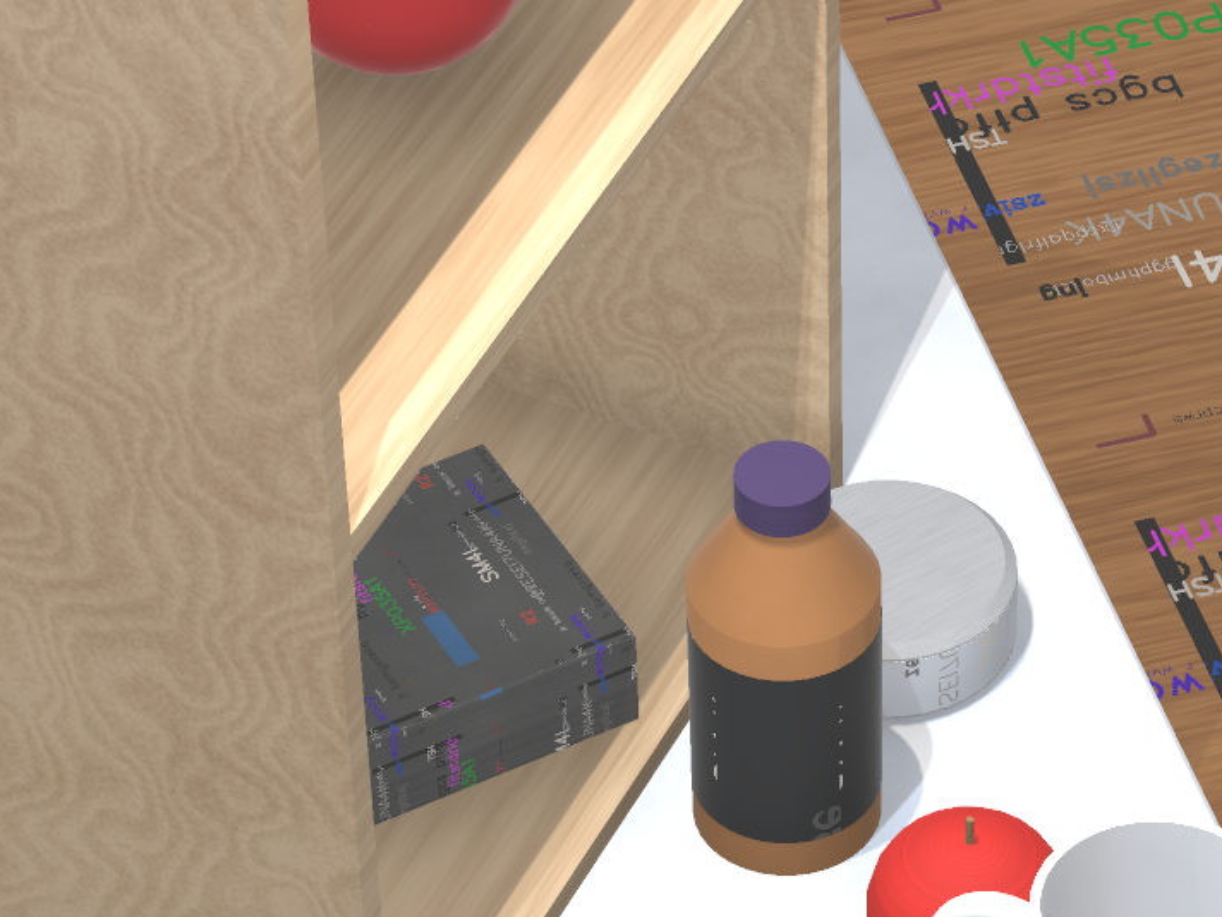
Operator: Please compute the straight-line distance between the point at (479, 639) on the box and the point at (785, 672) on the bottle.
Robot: 0.12 m
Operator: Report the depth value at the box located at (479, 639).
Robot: 2.04 m
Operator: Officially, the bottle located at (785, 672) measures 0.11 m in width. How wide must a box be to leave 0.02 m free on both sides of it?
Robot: 0.15 m
